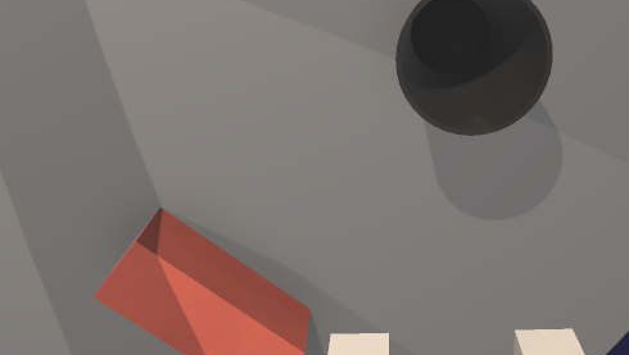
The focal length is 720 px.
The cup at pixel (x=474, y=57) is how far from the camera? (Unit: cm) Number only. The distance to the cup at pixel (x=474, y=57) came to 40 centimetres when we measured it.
40
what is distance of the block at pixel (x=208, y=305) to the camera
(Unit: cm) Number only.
40.7
